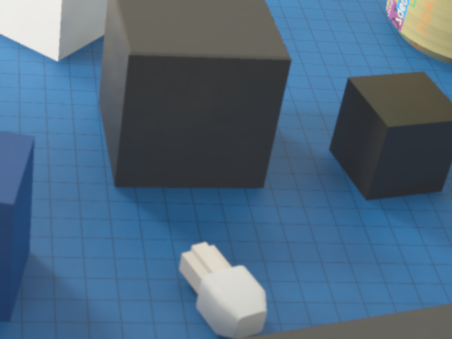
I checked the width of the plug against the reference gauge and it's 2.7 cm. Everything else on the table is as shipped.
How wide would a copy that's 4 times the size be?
Going by the figure you gave, it's 10.8 cm.
